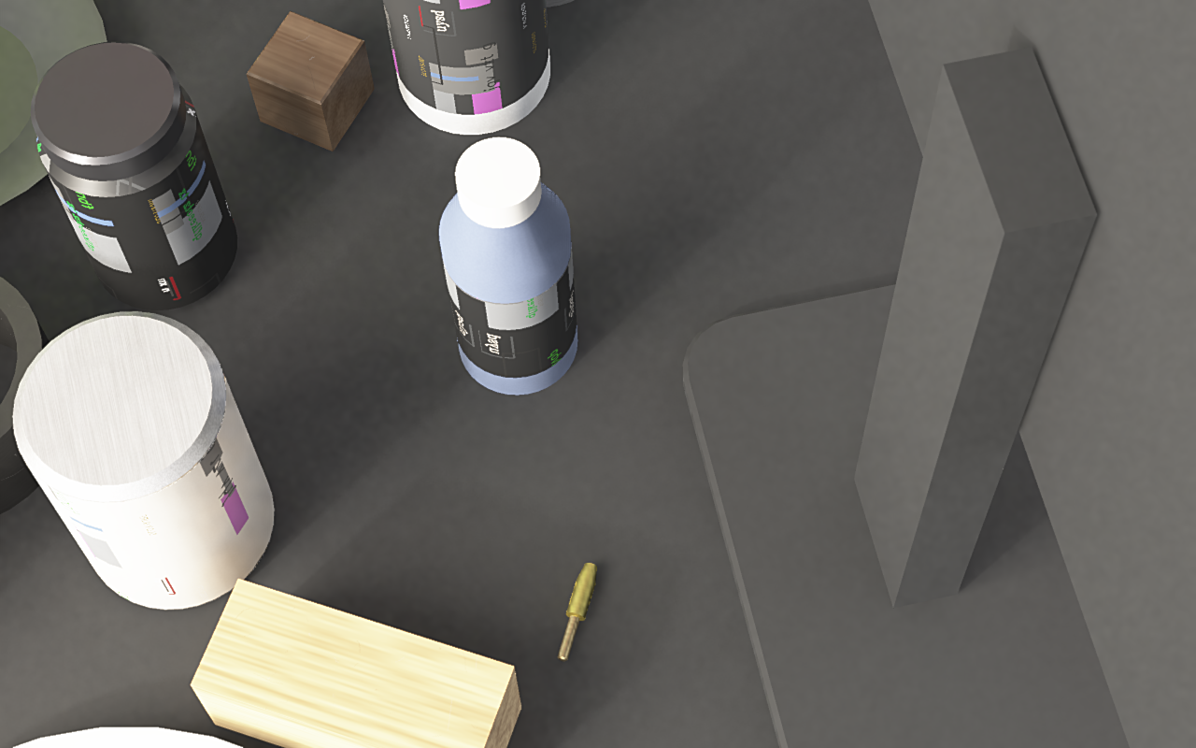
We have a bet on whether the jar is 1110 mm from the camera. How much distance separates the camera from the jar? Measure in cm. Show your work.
Physical size ≈ 5.9 cm
Edges: (65, 208), (205, 143)
Size in the image = √((205 - 65)² + (208 - 143)²) = 154 px
Focal length ≈ 2020 px
Depth = focal length · physical size / size in the image = 2020 · 5.9 / 154 = 77.4 cm
